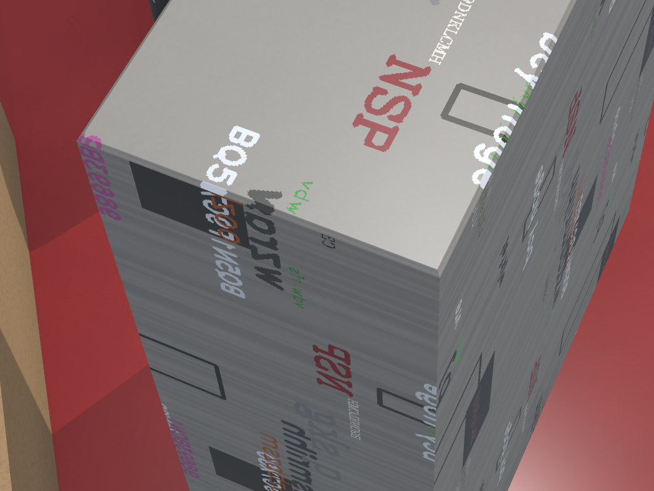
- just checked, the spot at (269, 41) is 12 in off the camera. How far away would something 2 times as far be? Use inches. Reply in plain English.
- It works out to 24 in.
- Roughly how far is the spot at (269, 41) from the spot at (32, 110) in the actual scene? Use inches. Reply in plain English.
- A string stretched from the spot at (269, 41) to the spot at (32, 110) would measure 13 in.
